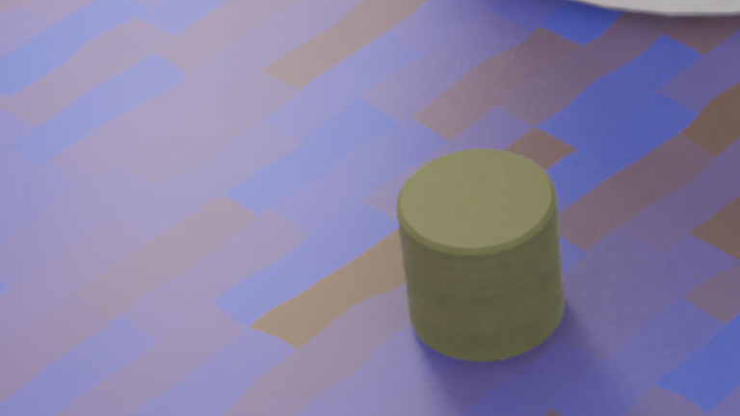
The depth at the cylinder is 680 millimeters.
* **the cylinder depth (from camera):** 680 millimeters
